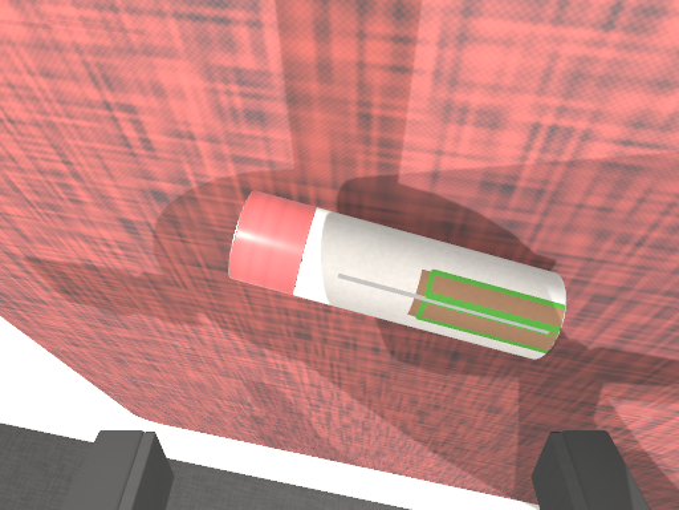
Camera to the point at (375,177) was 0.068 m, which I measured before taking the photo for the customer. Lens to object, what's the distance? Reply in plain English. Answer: The point at (375,177) has a depth from the camera of 0.068 m.
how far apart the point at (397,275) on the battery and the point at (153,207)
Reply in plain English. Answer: The direct distance between the point at (397,275) on the battery and the point at (153,207) works out to 0.043 m.
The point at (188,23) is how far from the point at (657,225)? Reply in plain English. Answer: The vector from the point at (657,225) to the point at (188,23) has a length of 0.059 m.
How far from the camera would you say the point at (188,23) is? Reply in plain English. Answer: The depth of the point at (188,23) is 0.054 m.
